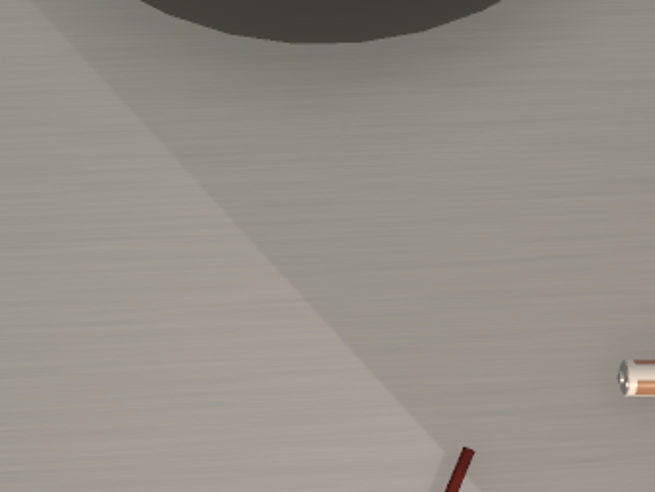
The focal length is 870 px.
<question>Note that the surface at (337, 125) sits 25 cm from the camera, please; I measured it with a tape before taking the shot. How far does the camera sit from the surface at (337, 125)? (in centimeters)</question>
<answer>25 cm.</answer>
